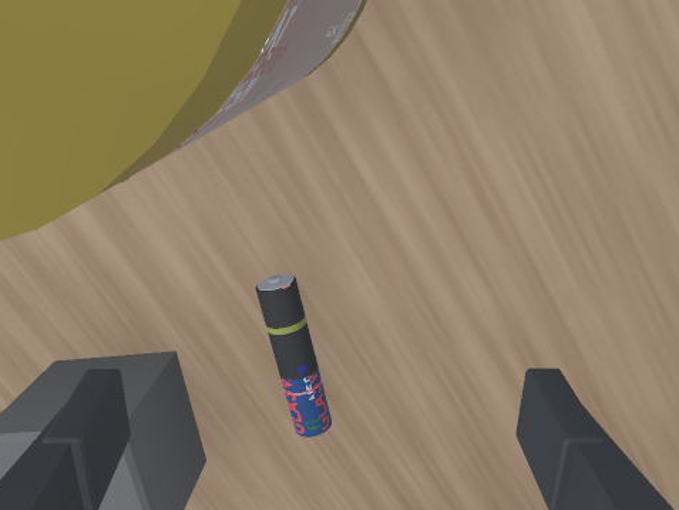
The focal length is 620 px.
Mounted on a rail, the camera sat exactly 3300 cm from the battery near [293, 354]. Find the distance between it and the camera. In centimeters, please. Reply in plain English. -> Roughly 15.7 cm. The 3300 cm figure must have the wrong number or unit.
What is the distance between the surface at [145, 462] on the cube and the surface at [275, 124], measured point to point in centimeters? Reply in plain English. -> Around 8.7 cm.
